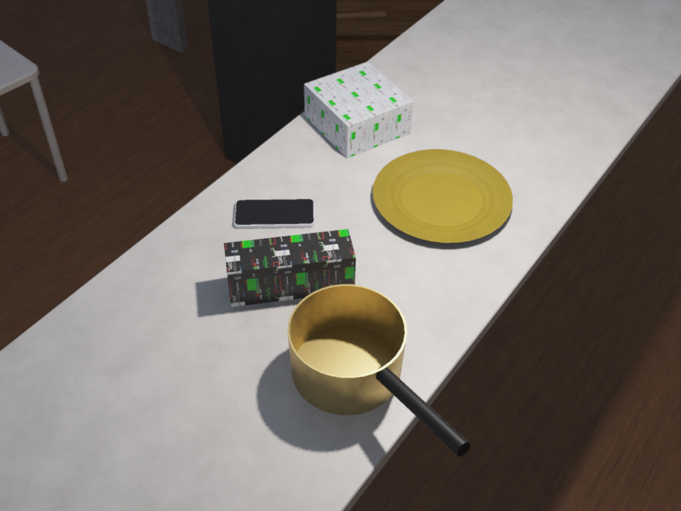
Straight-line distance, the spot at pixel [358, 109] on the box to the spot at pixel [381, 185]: 0.164 m.
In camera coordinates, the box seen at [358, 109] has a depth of 1.575 m.
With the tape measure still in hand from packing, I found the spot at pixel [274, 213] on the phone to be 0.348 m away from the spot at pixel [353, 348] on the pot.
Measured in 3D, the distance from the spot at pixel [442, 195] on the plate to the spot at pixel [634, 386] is 1.279 m.
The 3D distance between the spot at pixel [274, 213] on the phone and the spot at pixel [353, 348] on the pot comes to 0.348 m.
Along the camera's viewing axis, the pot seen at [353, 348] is 1.369 m out.
